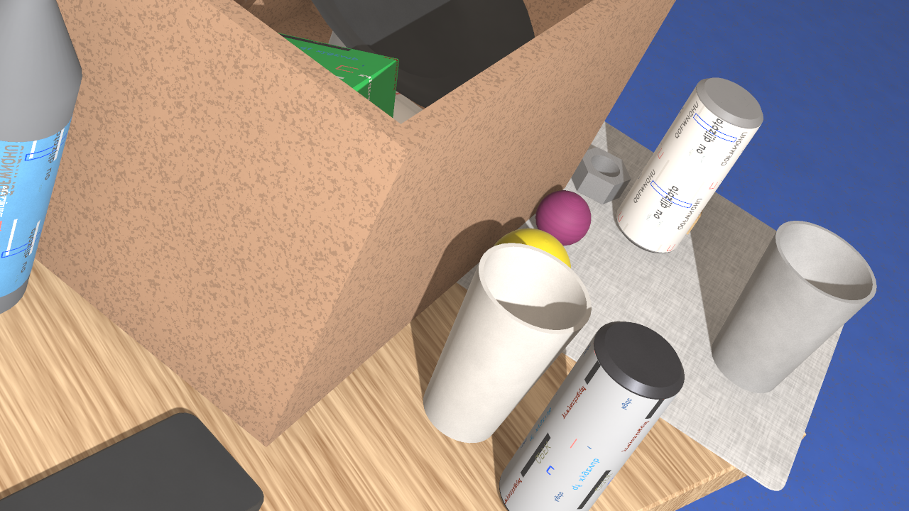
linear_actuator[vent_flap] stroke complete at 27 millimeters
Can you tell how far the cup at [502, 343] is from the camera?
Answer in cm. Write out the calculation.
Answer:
Actual span ~ 5.9 cm
Endpoints: (459, 311), (539, 378)
Span in pixels = sqrt((539 - 459)**2 + (378 - 311)**2) = 104 px
Focal length ~ 1340 px
Depth = focal length * actual span / span in pixels = 1340 * 5.9 / 104 = 76.0 cm
